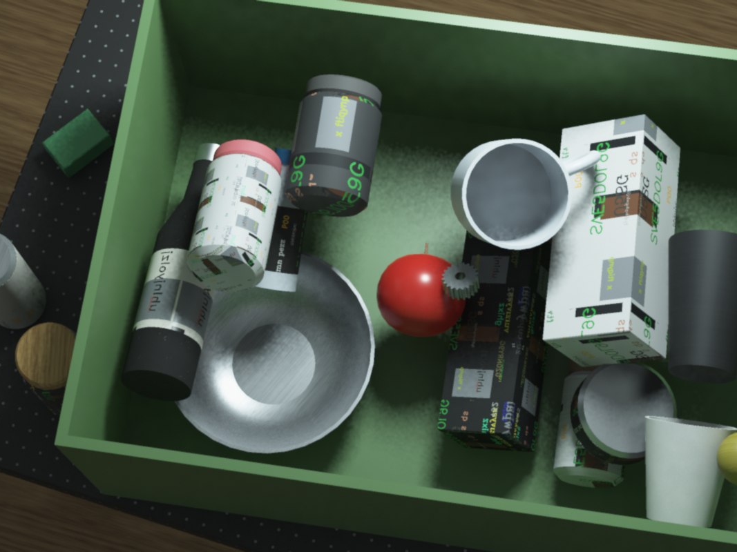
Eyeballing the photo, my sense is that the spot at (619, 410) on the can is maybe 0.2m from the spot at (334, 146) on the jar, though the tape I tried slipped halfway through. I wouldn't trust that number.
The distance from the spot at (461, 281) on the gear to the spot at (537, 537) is 0.2m.
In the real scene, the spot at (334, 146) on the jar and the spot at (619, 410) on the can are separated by 0.3m, point to point.
